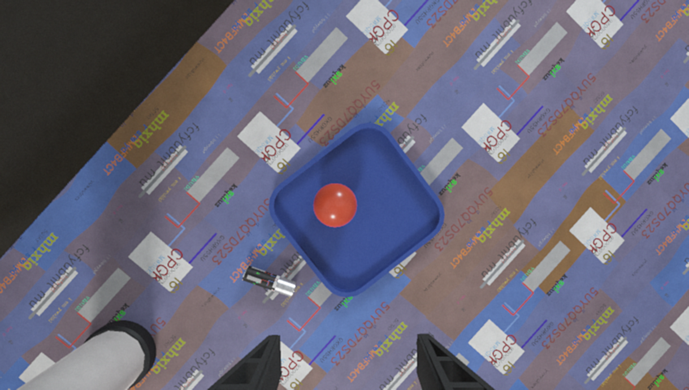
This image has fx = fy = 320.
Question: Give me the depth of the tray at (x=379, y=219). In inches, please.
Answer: 17.9 inches

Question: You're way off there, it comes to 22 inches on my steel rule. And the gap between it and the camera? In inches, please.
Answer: 22 inches

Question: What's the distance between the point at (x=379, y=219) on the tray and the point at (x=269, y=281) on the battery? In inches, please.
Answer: 8.3 inches

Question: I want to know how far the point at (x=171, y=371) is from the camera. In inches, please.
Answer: 21.8 inches

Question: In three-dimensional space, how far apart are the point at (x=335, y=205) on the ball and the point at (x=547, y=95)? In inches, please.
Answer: 16.8 inches

